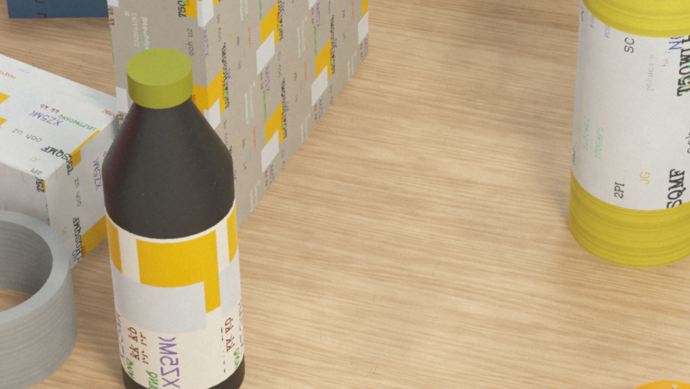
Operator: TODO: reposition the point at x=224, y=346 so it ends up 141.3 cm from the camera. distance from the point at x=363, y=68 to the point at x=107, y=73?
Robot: approximately 15.5 cm
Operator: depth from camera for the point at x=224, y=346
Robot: approximately 112.3 cm
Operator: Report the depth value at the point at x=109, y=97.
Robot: approximately 122.9 cm
